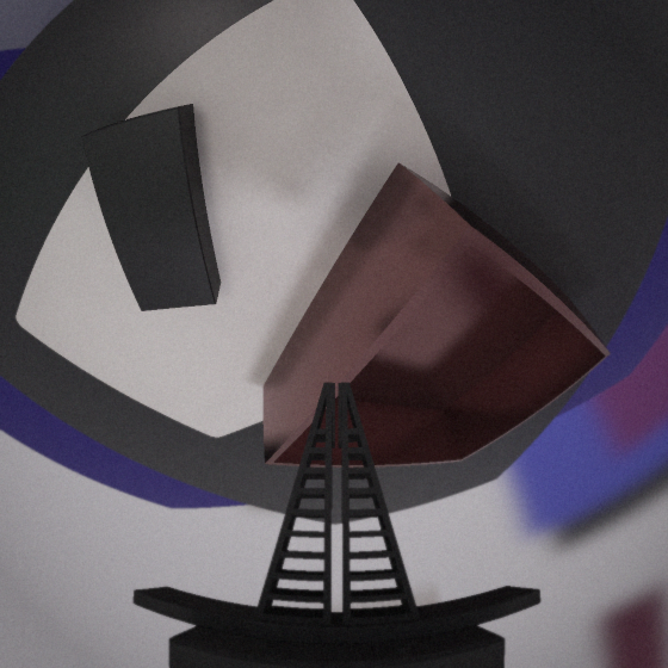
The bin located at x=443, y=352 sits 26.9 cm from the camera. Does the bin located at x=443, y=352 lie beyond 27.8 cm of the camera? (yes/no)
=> no
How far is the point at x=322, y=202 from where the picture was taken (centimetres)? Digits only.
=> 15.2
